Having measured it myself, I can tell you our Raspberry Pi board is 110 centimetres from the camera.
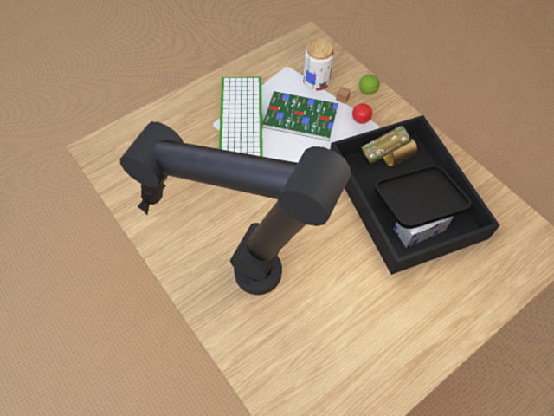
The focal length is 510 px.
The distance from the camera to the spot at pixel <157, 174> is 102 centimetres.
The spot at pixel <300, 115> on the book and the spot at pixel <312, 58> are 17 centimetres apart.
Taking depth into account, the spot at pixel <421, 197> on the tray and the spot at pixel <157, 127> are 72 centimetres apart.
